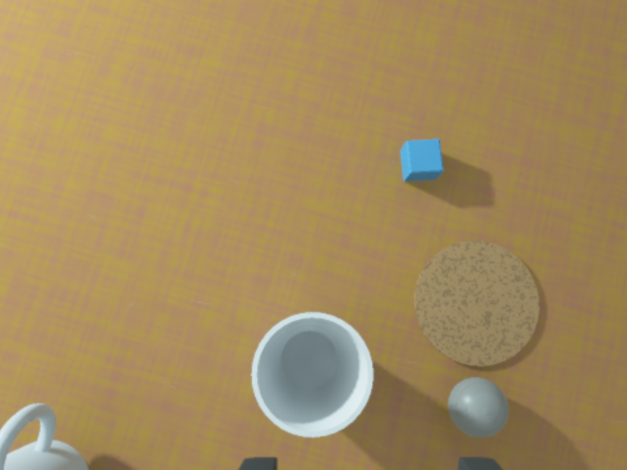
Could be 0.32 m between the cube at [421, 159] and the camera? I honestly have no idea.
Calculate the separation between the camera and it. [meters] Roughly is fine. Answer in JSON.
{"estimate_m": 0.42}

